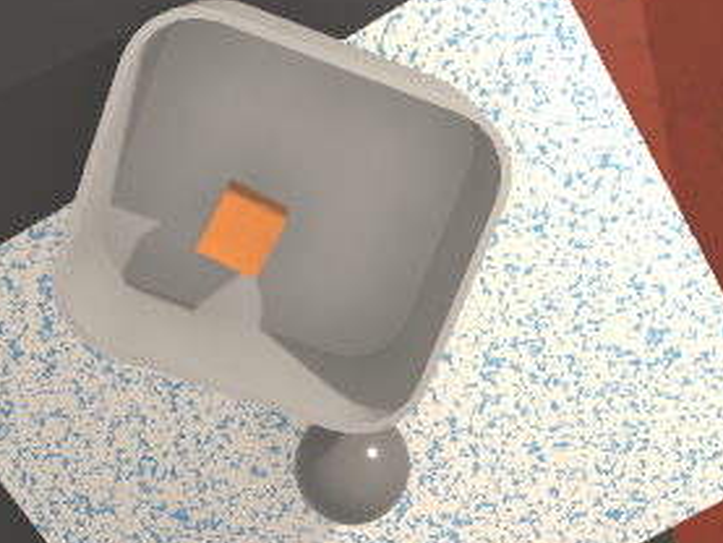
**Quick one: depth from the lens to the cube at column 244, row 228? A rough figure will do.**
19 inches

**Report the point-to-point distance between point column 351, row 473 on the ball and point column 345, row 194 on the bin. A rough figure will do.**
5 inches

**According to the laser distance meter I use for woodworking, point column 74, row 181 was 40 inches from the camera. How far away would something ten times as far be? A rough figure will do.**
400 inches

